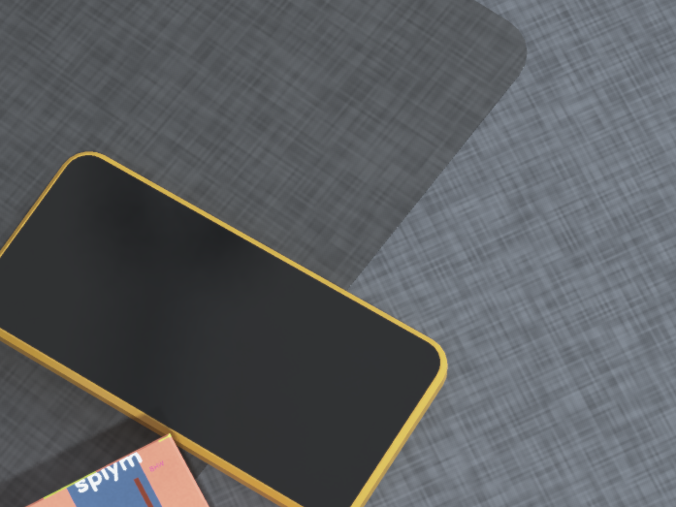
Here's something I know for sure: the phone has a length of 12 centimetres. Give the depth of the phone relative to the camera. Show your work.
Real span = 12.0 cm (from the question)
Edges: (20, 224), (400, 449)
Span in the image = sqrt((400 - 20)^2 + (449 - 224)^2) = 442 px
Focal length ≈ 2510 px
Distance = focal length * real span / span in the image = 2510 * 12.0 / 442 = 68.1 cm
